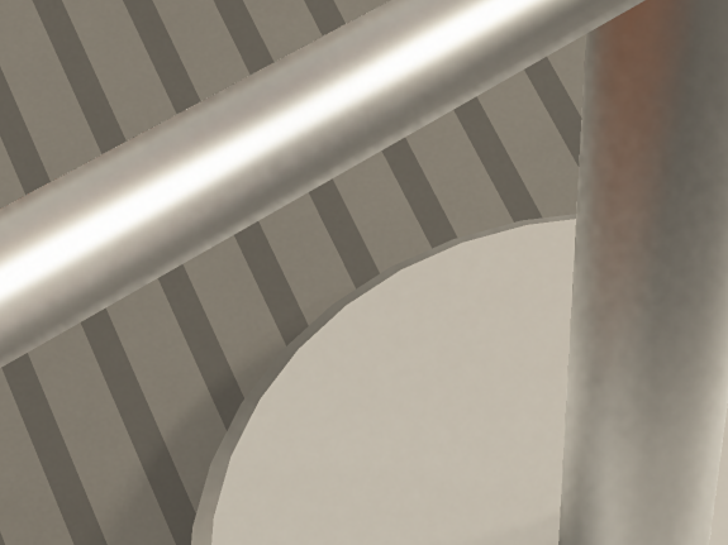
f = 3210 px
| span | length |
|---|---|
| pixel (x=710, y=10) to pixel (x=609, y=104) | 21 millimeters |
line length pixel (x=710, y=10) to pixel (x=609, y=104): 21 millimeters
